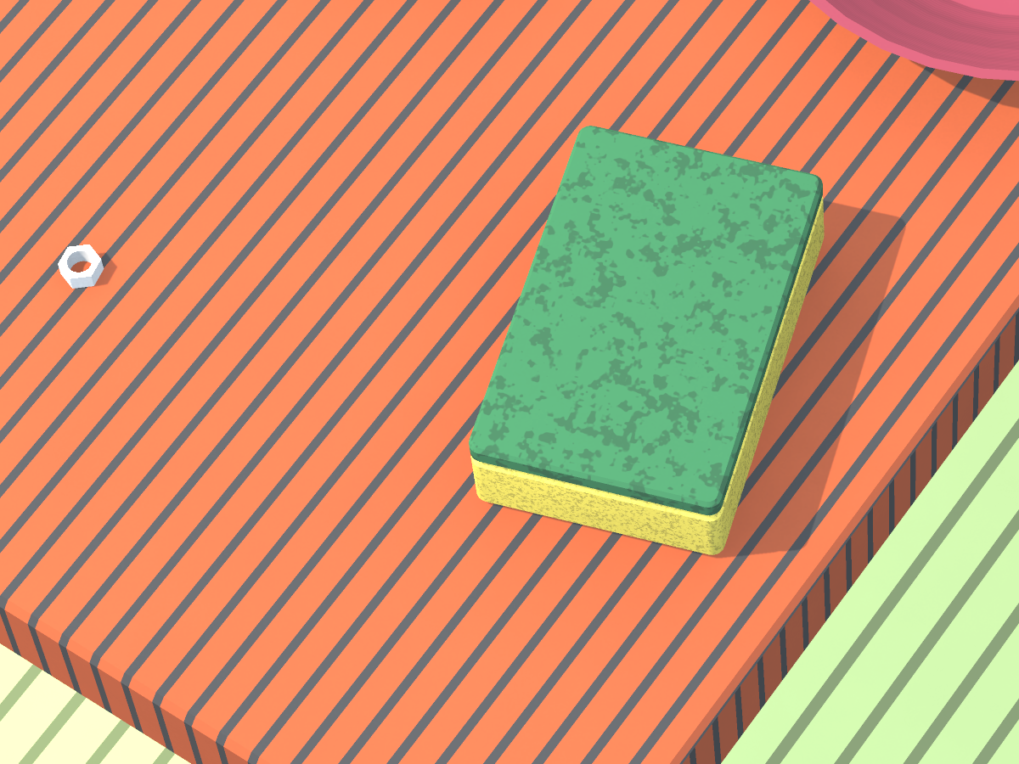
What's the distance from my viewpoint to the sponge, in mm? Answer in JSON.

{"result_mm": 1137}

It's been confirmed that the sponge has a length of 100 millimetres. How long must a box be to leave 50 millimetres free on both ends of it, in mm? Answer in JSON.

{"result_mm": 200}

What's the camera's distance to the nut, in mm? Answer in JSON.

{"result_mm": 1186}

